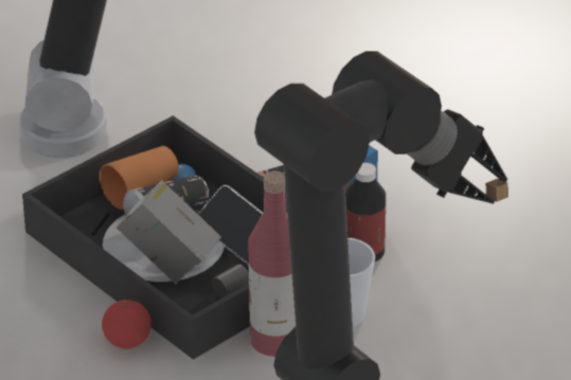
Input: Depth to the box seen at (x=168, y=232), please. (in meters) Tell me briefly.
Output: Depth: 3.94 meters.
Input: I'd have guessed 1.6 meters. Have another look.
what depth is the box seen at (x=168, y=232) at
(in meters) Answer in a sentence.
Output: It's roughly 3.94 meters from the lens.
